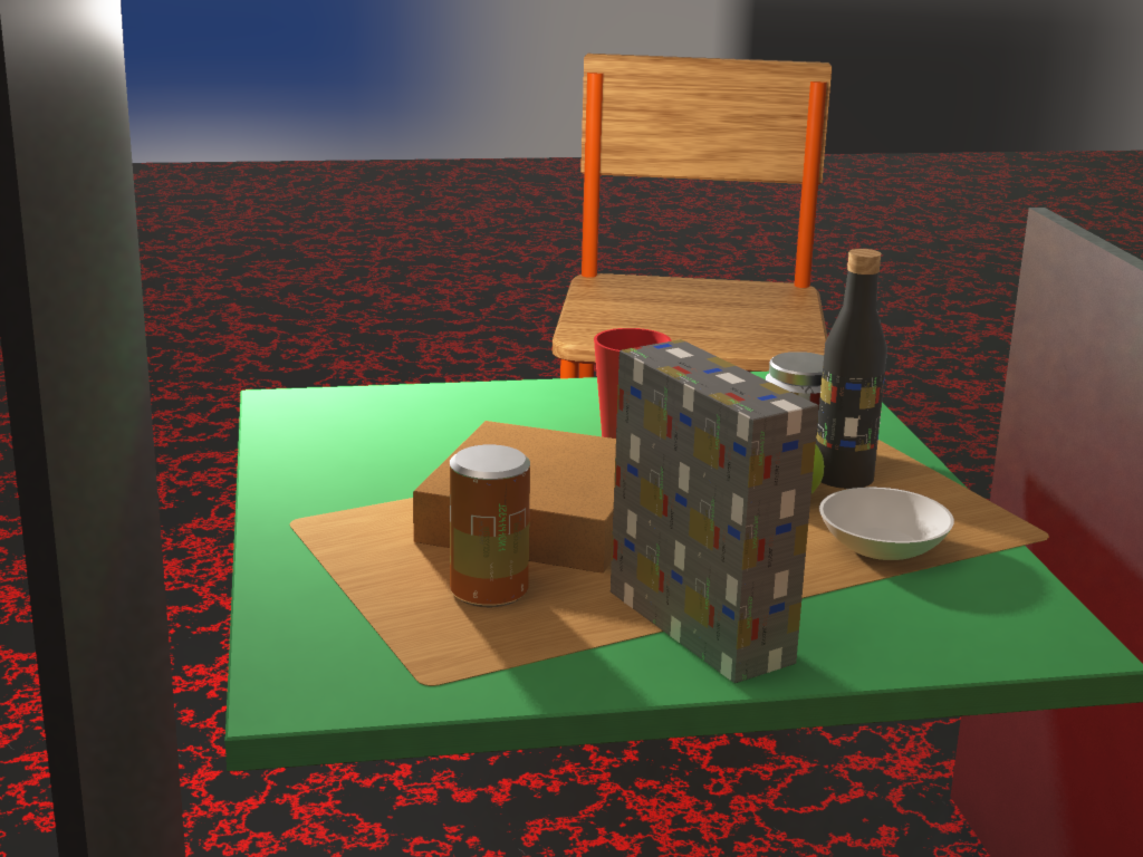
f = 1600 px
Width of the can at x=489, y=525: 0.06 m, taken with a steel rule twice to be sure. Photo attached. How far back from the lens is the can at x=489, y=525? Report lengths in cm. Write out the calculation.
Physical size ≈ 6.0 cm (from the question)
Endpoints: (450, 526), (528, 526)
Size in pixels = 528 − 450 = 78 px
Distance = focal length × physical size ÷ size in pixels = 1600 × 6.0 ÷ 78 = 123.1 cm
